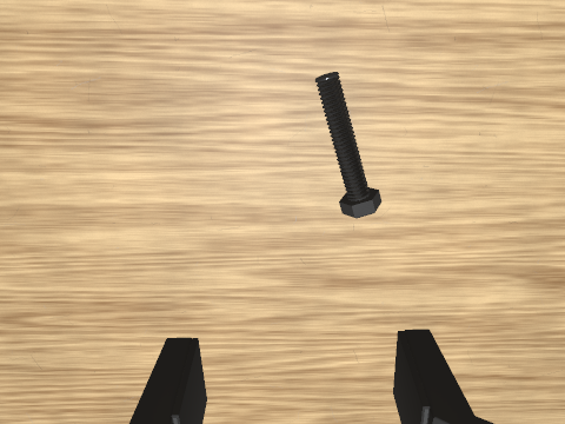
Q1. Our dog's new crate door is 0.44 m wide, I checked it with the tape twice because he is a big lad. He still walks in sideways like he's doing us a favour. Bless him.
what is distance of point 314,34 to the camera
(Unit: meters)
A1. 0.296

